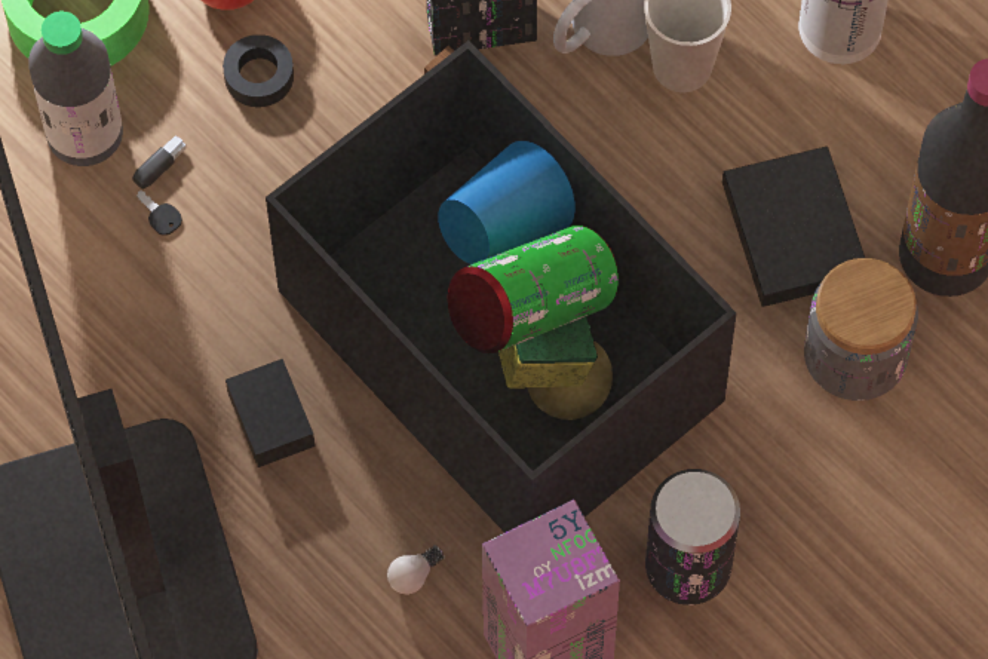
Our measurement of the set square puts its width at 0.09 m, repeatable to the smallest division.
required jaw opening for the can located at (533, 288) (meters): 0.07
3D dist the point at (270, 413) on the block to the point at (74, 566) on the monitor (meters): 0.19
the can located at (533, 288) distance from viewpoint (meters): 2.75
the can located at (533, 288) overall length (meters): 0.13
